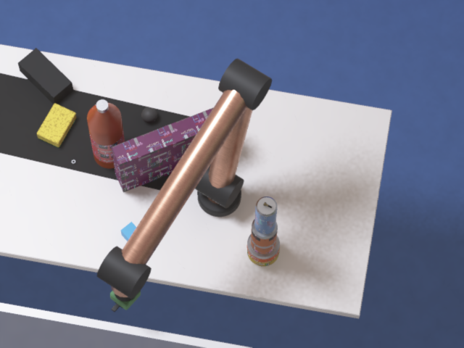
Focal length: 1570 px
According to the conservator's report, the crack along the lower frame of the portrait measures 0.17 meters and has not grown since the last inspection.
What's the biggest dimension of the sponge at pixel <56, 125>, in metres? 0.11
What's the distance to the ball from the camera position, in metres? 4.23
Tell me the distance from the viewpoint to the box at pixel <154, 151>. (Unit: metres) 4.03
